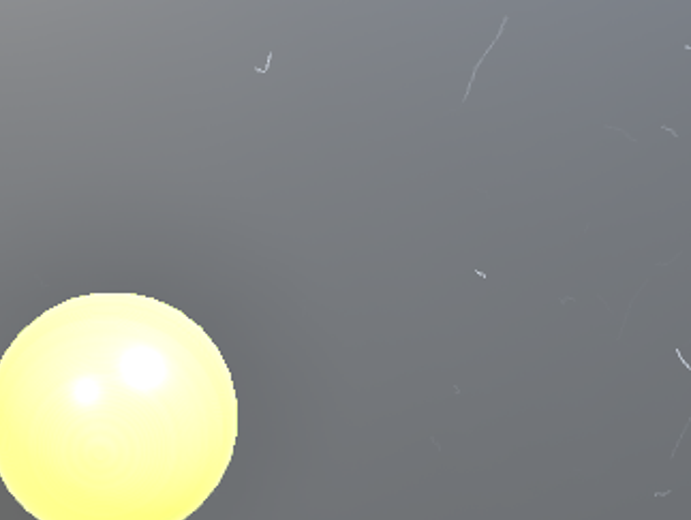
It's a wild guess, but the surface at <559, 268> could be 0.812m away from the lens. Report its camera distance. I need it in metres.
about 0.304m
